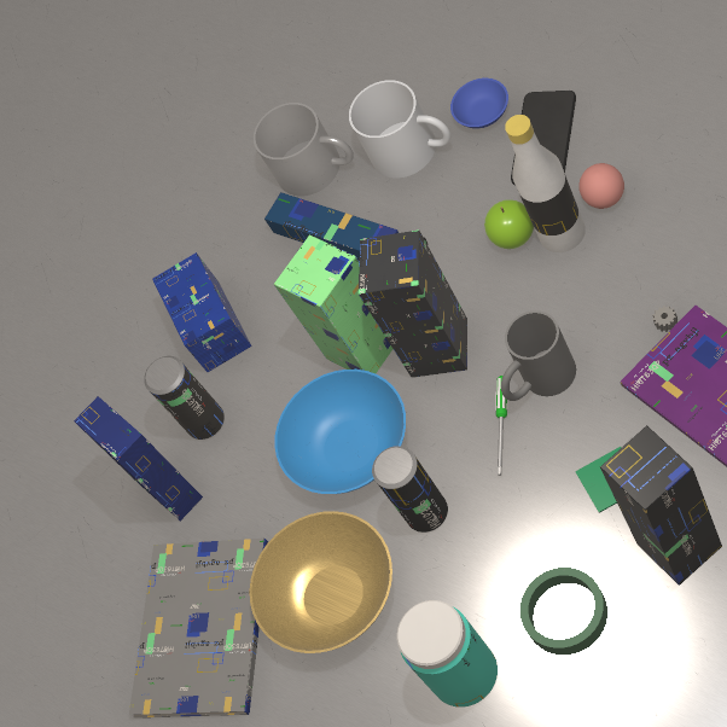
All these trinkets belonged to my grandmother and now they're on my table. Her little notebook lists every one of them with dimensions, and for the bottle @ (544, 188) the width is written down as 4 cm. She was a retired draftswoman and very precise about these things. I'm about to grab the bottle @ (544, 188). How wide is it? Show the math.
Physical size ≈ 4.0 cm, as given
So the width is 4.0 cm.
